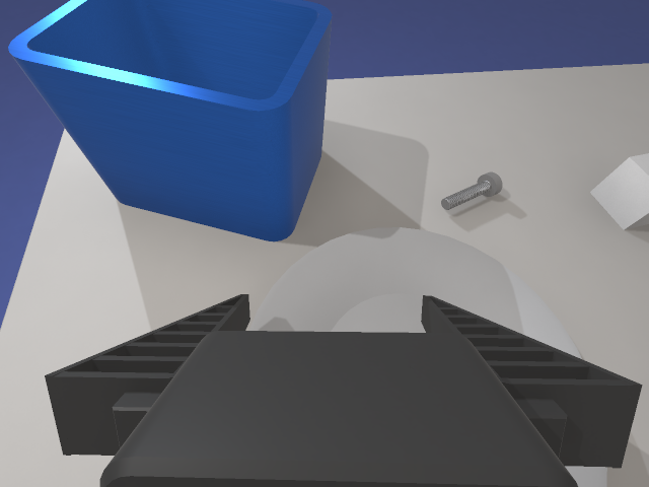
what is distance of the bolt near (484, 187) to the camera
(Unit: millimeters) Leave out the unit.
212

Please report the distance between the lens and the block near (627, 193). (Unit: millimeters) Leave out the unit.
208

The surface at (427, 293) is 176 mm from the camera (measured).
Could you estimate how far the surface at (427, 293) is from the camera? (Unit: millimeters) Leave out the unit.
176

